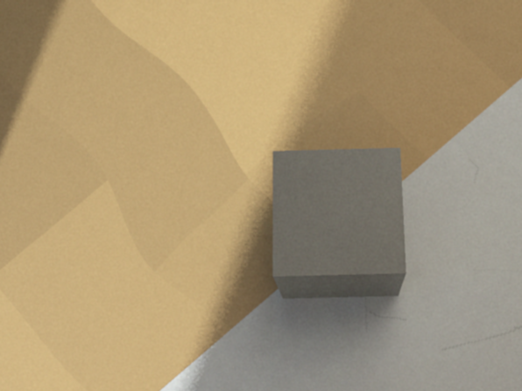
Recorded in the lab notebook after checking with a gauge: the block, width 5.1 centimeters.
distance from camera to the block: 32.4 centimeters
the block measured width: 5.1 centimeters
